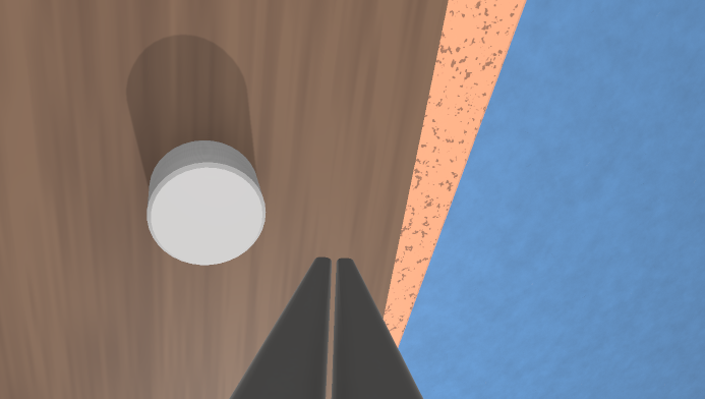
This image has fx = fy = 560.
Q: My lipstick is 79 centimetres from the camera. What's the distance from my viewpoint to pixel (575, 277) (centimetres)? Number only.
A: 160.5
